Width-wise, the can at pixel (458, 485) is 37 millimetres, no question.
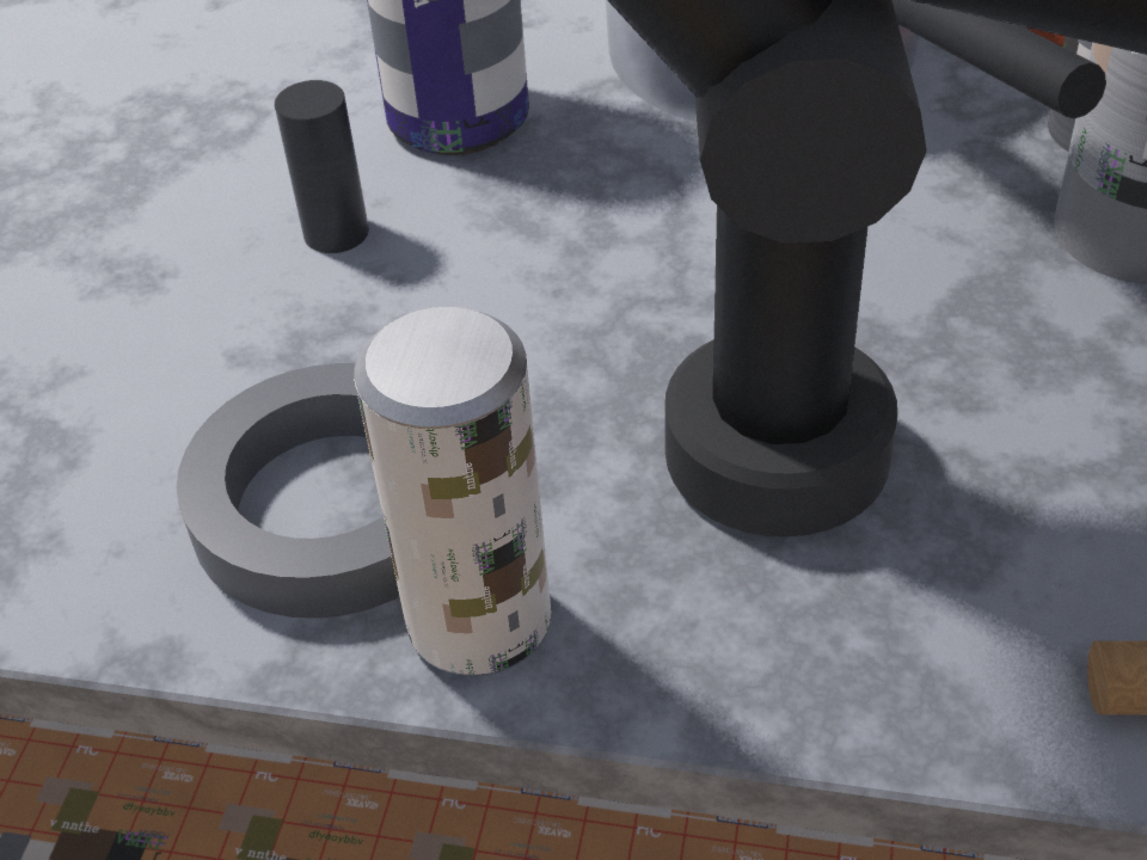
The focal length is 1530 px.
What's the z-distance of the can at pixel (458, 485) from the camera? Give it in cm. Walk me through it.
Real span = 3.7 cm, as given
Edge pixels: (381, 507), (536, 475)
Span in the image = √((536 − 381)² + (507 − 475)²) = 158 px
Distance = focal length × real span ÷ span in the image = 1530 × 3.7 ÷ 158 = 35.8 cm
